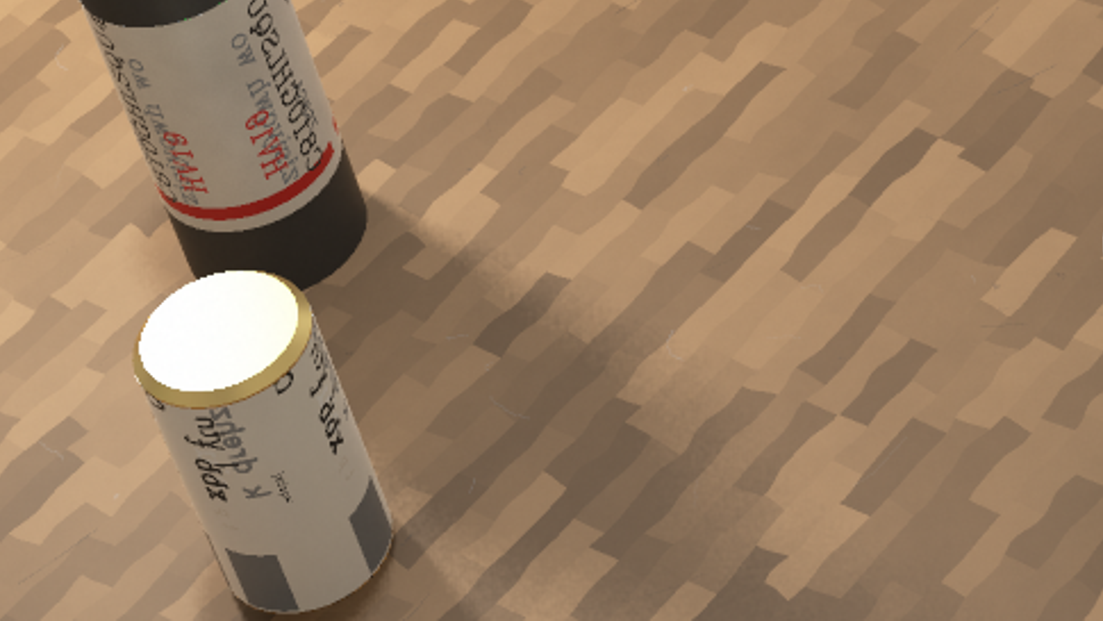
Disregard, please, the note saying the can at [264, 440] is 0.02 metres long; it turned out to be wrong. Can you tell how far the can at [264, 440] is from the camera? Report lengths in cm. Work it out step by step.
Actual size ≈ 13.3 cm
Edge pixels: (196, 280), (336, 601)
Size in pixels = √((336 - 196)² + (601 - 280)²) = 350 px
Focal length ≈ 3950 px
Depth = focal length · actual size / size in pixels = 3950 · 13.3 / 350 = 150.1 cm
